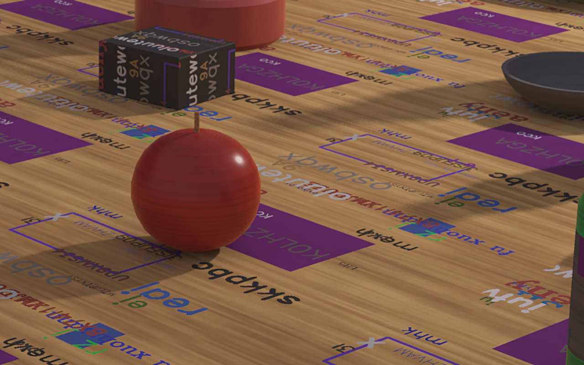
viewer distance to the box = 46.9 inches
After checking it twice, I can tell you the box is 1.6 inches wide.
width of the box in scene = 1.6 inches
